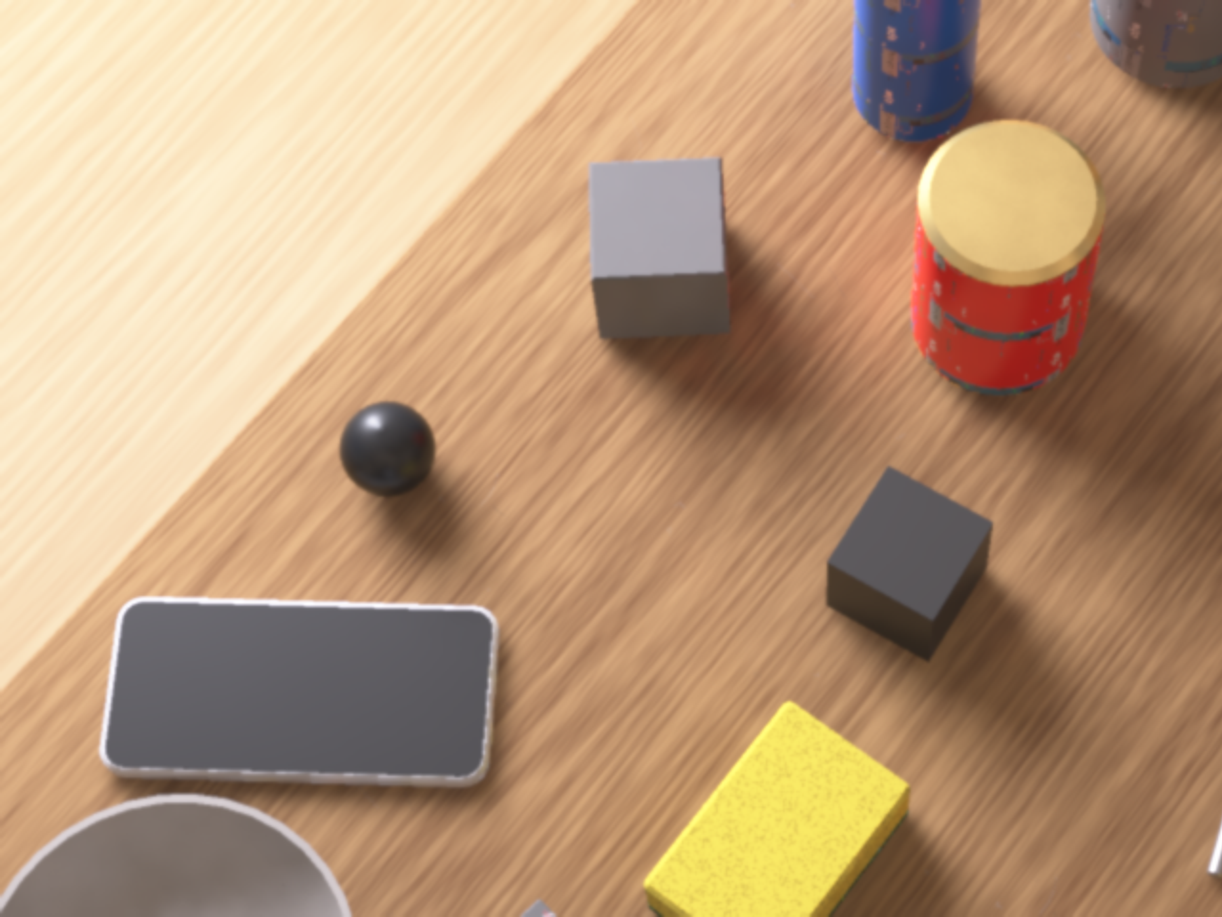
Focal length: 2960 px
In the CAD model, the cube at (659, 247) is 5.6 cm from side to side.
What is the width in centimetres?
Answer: 5.6 centimetres
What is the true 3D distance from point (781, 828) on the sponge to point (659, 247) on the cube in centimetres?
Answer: ~24.8 centimetres
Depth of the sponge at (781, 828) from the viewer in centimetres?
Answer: ~114.9 centimetres
